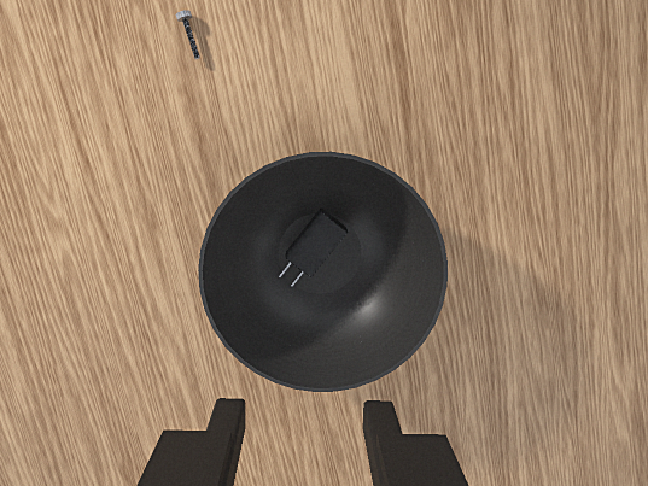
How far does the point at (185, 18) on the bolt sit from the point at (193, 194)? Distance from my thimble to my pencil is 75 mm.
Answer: Around 140 mm, point to point.
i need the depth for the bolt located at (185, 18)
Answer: That's 360 mm.
